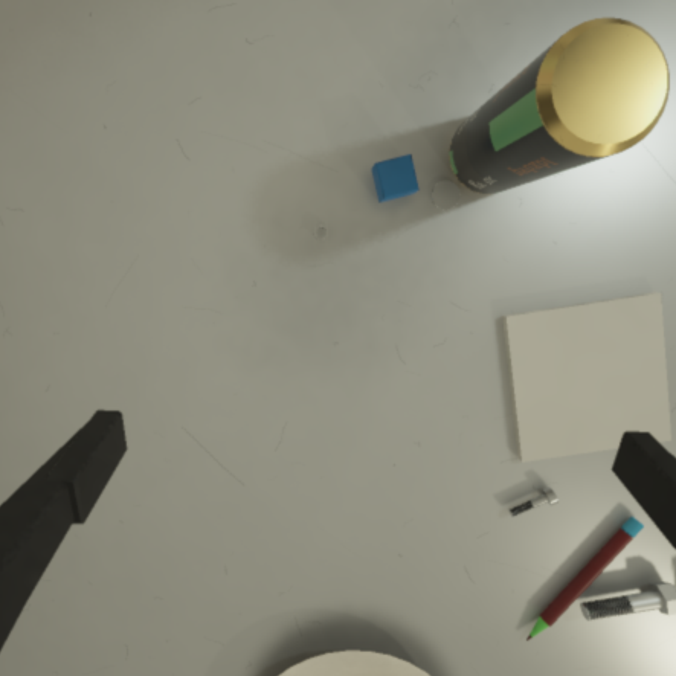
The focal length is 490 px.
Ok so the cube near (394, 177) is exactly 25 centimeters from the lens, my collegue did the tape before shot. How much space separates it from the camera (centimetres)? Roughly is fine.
The camera is 25 centimeters from the cube near (394, 177).
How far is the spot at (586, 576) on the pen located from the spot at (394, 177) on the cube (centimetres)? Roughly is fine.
It comes to 26 centimeters.
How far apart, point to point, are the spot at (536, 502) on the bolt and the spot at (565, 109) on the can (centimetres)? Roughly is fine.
I get 22 centimeters.
